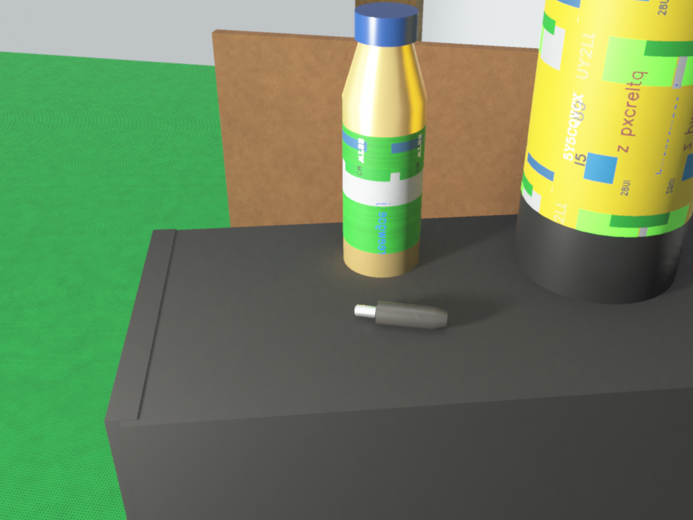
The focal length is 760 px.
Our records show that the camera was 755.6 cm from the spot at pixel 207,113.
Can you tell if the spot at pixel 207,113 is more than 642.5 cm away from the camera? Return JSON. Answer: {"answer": true}
